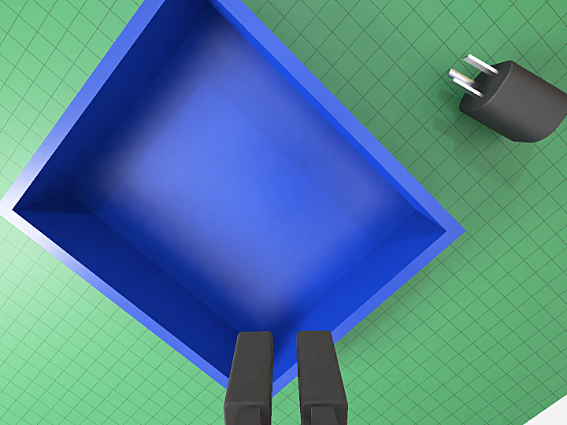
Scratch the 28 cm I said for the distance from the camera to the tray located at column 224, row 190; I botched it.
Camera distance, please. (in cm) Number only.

21.2

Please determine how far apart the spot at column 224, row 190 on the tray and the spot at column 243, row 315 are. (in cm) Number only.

9.1

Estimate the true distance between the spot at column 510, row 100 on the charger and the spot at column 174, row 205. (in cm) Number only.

19.7

